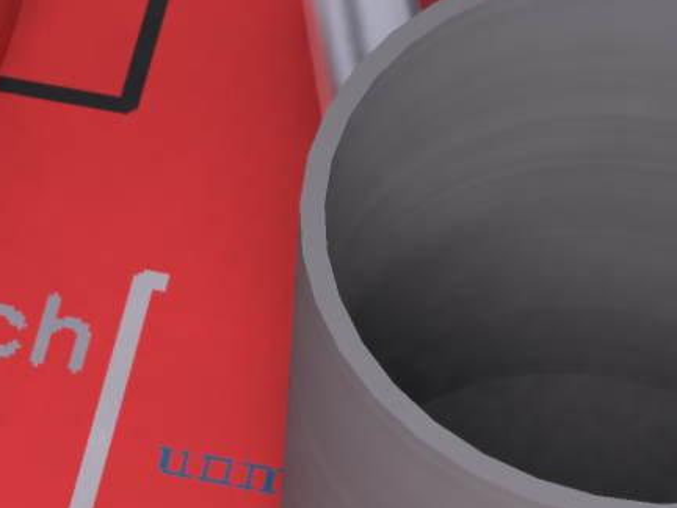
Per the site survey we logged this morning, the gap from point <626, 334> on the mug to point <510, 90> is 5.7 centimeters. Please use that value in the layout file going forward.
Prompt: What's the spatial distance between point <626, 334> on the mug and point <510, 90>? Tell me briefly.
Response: It comes to 5.7 centimeters.

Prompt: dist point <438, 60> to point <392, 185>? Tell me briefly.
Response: 2 centimeters

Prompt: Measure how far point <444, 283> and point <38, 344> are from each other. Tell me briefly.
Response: 6.2 centimeters

